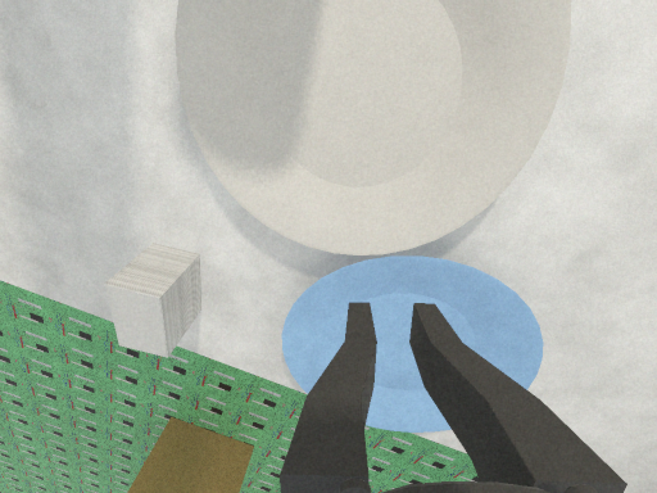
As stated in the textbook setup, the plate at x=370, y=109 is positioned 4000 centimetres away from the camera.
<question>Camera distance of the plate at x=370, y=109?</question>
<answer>4000 centimetres can't be right. It looks like about 20.1 centimetres.</answer>
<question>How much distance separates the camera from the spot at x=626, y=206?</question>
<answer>21.3 centimetres.</answer>
